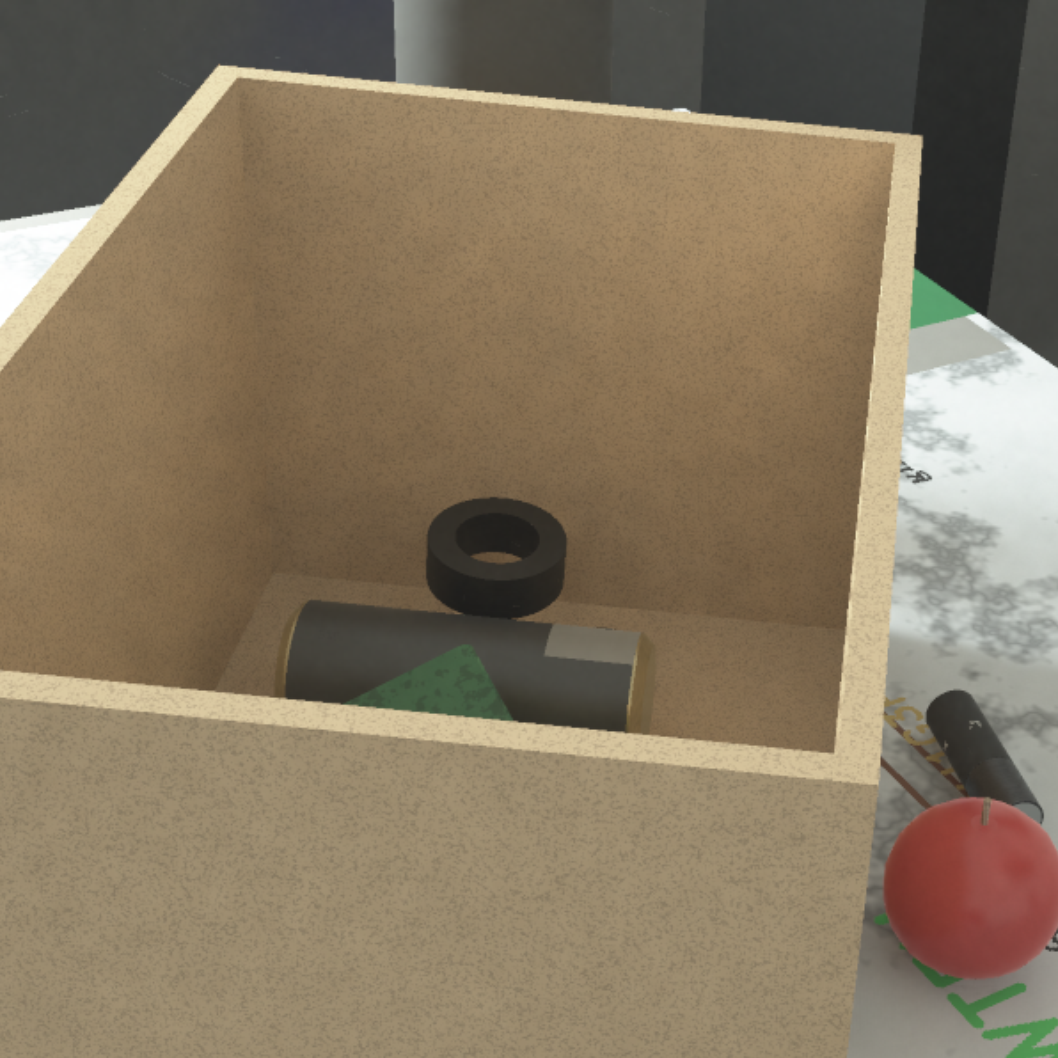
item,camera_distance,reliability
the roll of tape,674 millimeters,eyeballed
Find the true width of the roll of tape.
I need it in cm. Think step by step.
Depth ≈ 82.4 cm
Endpoints: (426, 551), (564, 563)
Apparent span = √((564 − 426)² + (563 − 551)²) = 139 px
Focal length ≈ 2180 px
Physical span = depth × apparent span ÷ focal length = 82.4 × 139 ÷ 2180 = 5.3 cm
